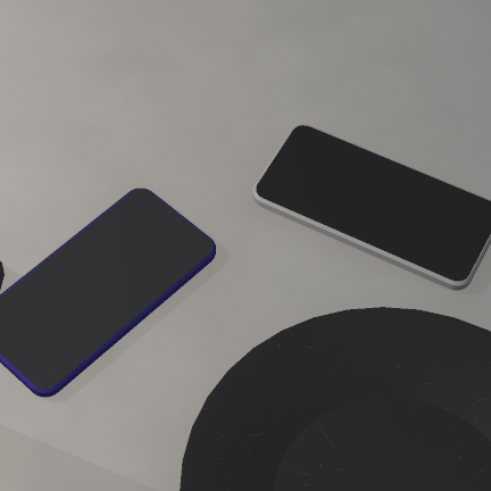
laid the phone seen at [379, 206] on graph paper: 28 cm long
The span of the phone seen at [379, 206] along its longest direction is 28 cm.
